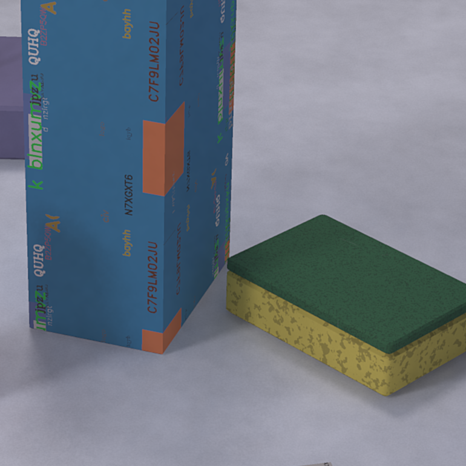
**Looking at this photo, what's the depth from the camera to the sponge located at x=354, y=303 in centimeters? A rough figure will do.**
Roughly 94 cm

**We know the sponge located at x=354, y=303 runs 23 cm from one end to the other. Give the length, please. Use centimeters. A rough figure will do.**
23 cm

